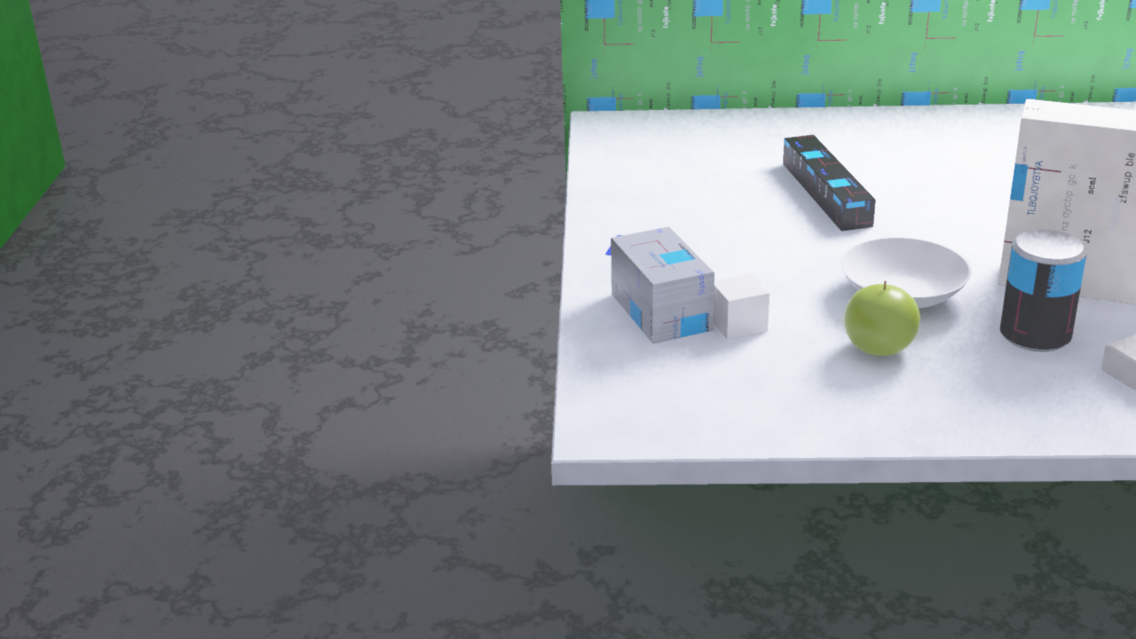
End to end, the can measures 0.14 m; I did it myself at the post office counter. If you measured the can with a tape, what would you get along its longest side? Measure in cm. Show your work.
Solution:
Actual size ≈ 14.0 cm (given)
So the length is 14.0 cm.
